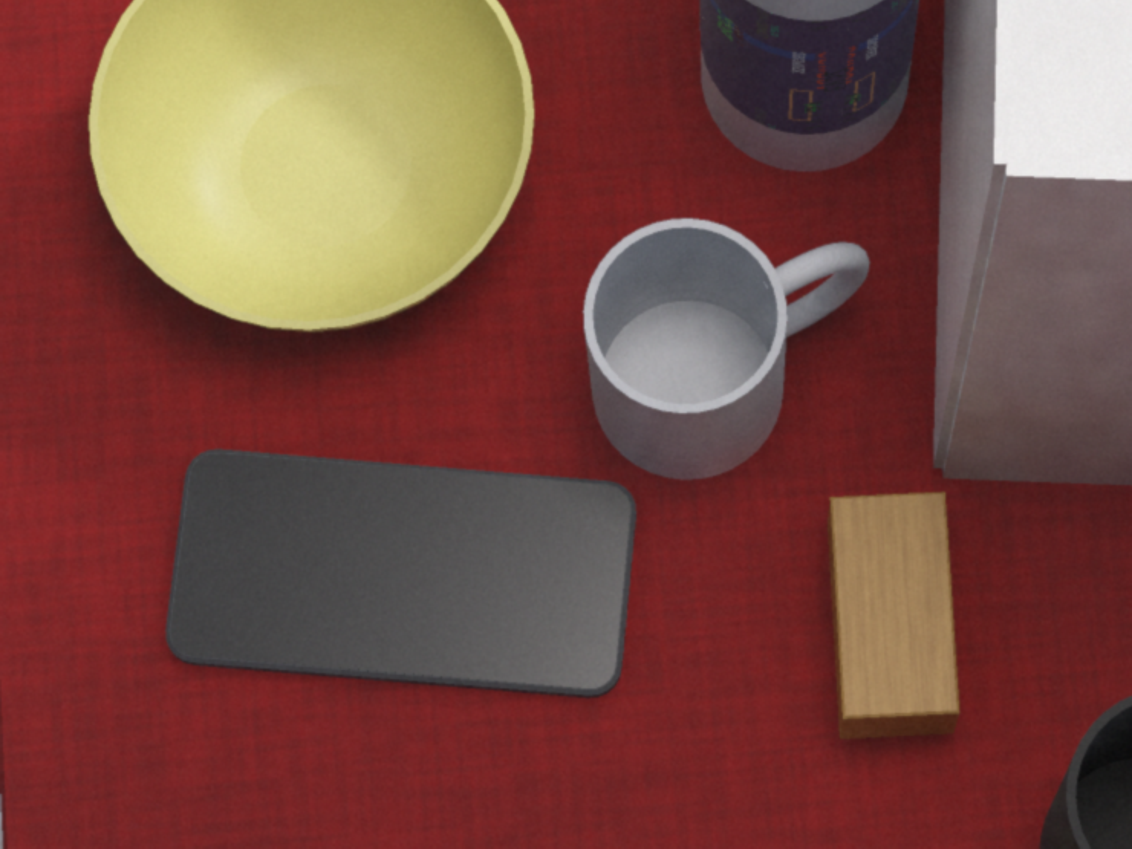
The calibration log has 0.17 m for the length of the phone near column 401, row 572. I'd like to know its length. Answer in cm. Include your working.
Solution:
Physical size = 17.0 cm, as given
So the length is 17.0 cm.
